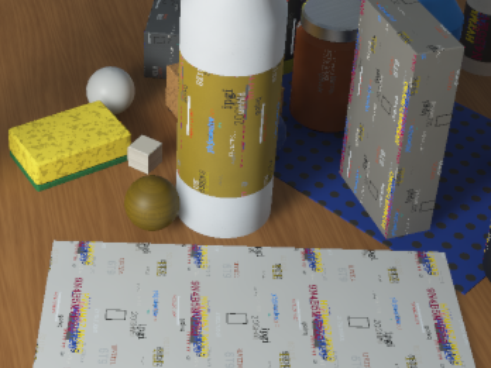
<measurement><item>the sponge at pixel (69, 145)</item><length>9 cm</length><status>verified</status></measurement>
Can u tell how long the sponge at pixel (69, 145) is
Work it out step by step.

Physical size: about 9.0 cm (given)
Answer: 9.0 cm
